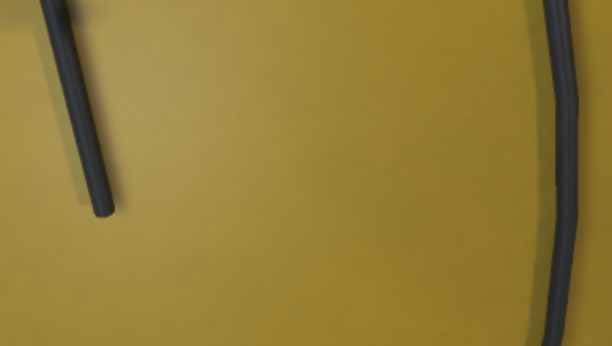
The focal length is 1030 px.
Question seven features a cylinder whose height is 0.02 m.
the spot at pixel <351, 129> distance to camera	0.22 m
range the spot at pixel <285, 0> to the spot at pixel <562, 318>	0.11 m
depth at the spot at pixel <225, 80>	0.21 m
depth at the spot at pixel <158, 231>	0.24 m
